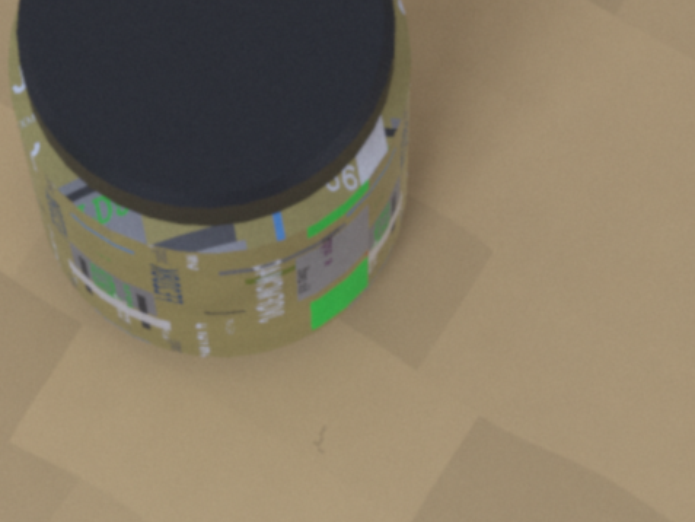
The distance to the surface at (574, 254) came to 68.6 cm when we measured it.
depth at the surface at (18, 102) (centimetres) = 62.5
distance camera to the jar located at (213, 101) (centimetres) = 60.9
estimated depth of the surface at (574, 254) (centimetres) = 68.6
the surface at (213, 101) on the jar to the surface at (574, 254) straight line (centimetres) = 9.8
